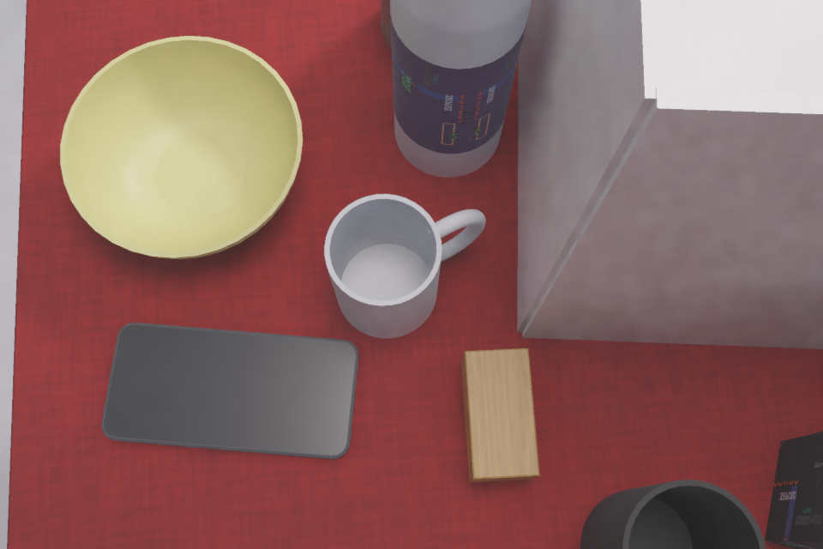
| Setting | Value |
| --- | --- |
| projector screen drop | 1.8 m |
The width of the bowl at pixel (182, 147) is 0.15 m.
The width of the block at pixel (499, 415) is 0.04 m.
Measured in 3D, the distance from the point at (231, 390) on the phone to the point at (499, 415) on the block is 0.17 m.
